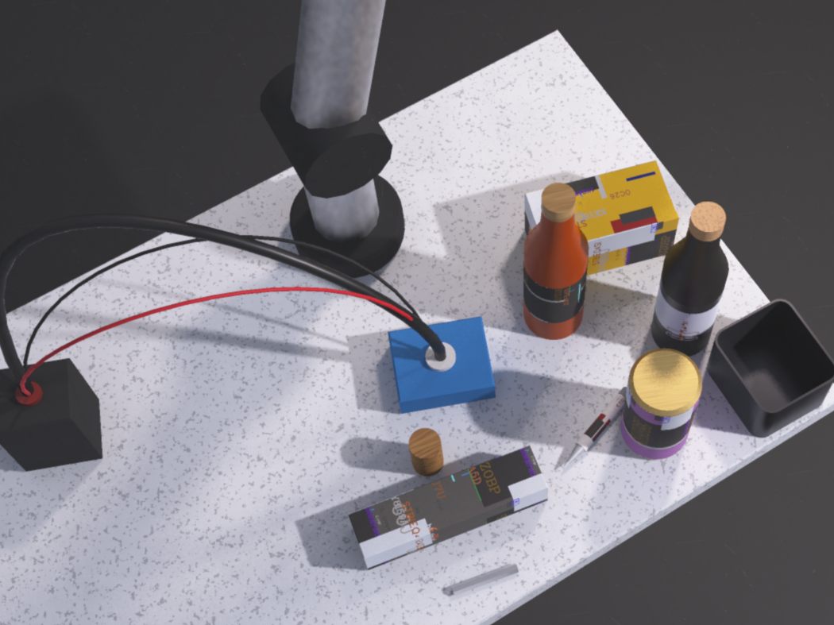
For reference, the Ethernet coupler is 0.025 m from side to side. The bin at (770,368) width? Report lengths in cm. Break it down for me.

Distance from the camera ≈ 136.3 cm
Edge pixels: (726, 398), (815, 336)
Size in the image = √((815 − 726)² + (398 − 336)²) = 108 px
Focal length ≈ 1420 px
True size = distance from the camera × size in the image ÷ focal length = 136.3 × 108 ÷ 1420 = 10.4 cm
